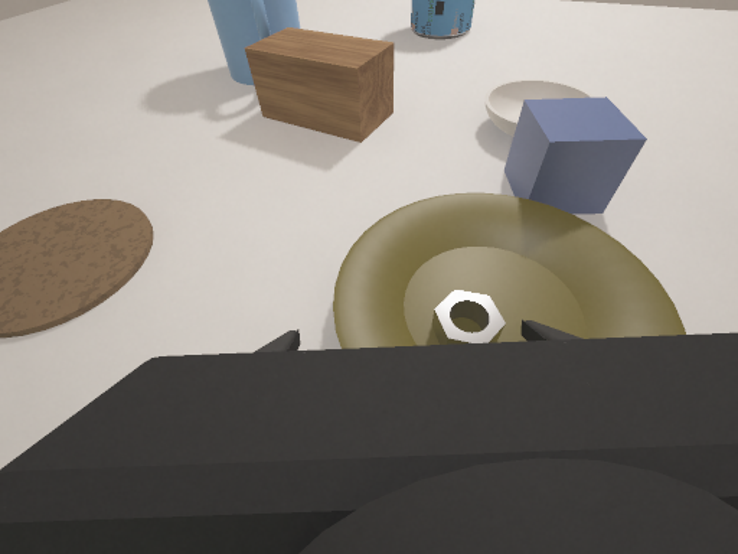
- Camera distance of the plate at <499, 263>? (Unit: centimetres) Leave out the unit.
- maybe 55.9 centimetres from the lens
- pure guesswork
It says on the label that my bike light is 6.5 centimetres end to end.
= 18.7
